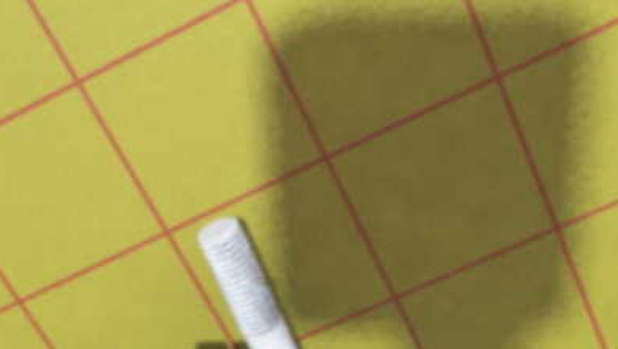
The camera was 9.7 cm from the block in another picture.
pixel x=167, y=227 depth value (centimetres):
12.8
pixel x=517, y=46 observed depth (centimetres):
12.4
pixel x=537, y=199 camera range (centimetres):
13.2
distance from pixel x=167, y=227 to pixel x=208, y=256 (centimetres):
1
